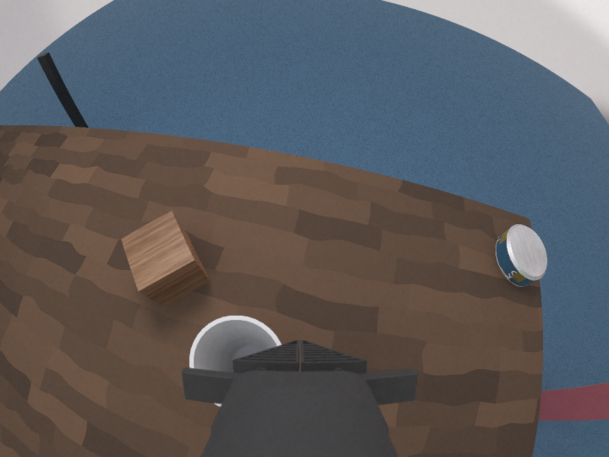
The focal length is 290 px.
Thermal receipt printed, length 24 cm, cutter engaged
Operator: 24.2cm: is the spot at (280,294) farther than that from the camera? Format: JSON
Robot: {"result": true}
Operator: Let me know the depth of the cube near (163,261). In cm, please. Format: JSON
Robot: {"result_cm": 24}
